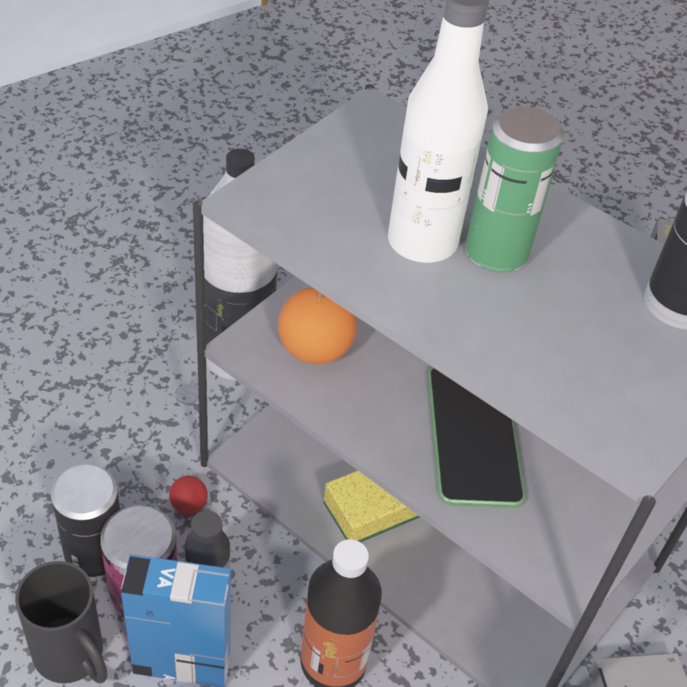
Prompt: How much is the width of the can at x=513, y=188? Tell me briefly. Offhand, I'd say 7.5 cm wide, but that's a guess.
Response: Probably around 5.1 cm.

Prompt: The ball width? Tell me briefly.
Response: roughly 4.1 cm

